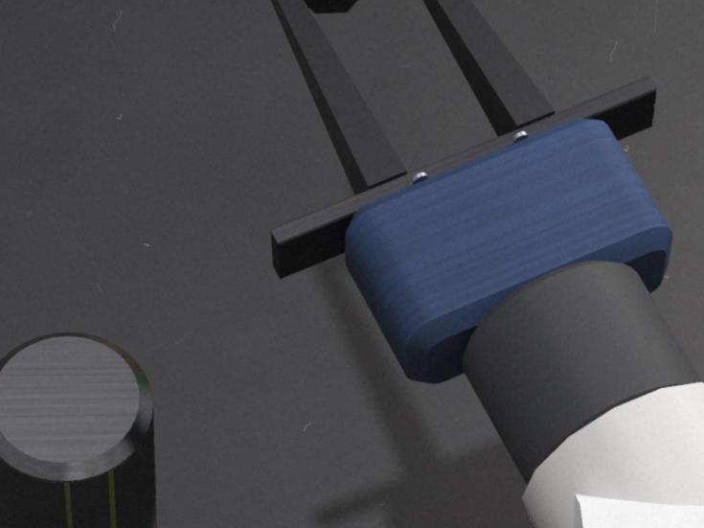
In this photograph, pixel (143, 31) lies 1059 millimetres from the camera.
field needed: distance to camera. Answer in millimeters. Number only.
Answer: 1059
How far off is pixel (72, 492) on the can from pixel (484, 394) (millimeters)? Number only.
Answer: 114
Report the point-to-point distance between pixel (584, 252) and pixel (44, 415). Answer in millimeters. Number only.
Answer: 149
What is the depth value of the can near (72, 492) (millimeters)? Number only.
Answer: 842
